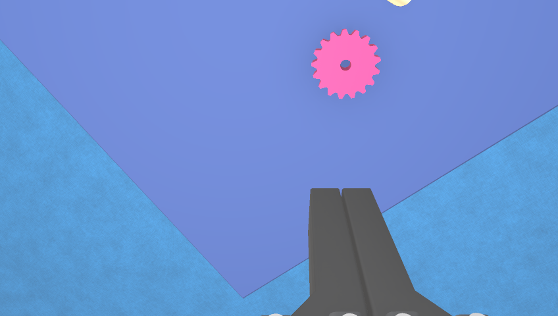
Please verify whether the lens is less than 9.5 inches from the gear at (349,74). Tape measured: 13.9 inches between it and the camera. No
